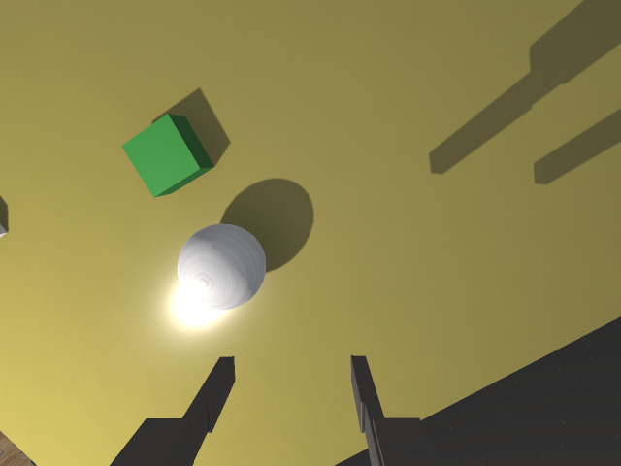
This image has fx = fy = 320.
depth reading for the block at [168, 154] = 24 cm
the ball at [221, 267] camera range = 22 cm
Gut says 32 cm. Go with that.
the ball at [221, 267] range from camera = 22 cm
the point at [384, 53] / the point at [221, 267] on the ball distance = 19 cm
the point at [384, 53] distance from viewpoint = 22 cm
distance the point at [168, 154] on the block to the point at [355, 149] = 14 cm
